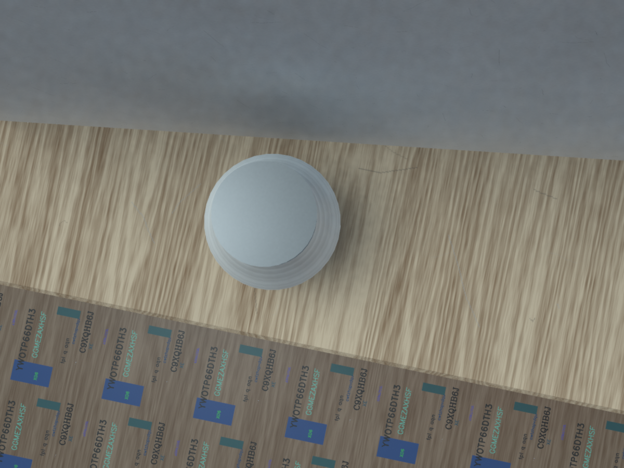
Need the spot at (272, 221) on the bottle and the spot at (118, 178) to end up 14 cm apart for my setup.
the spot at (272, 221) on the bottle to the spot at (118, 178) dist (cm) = 16
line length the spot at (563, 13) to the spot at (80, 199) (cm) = 24
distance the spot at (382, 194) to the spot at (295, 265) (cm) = 12
